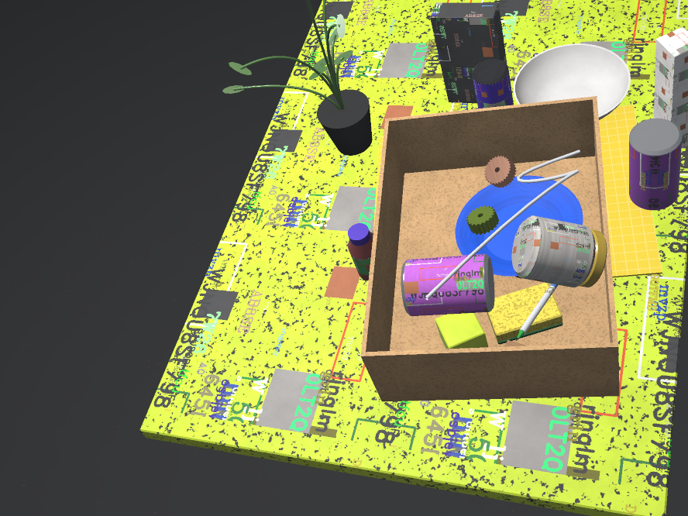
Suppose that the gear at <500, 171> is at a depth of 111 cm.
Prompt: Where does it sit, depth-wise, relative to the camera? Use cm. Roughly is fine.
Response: 111

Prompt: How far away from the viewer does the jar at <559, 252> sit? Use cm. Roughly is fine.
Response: 92

